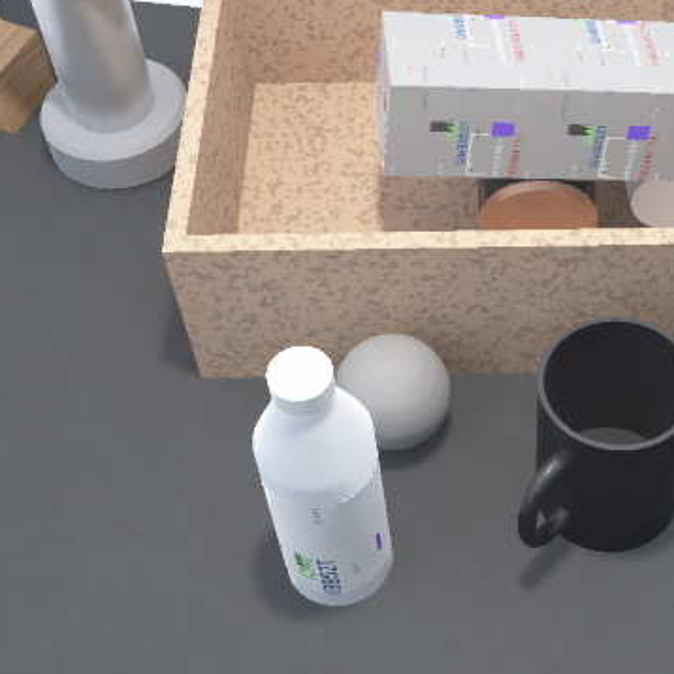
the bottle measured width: 55 mm
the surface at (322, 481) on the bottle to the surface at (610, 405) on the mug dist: 209 mm
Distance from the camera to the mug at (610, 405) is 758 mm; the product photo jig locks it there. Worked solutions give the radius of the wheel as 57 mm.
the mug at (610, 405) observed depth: 758 mm
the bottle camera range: 625 mm
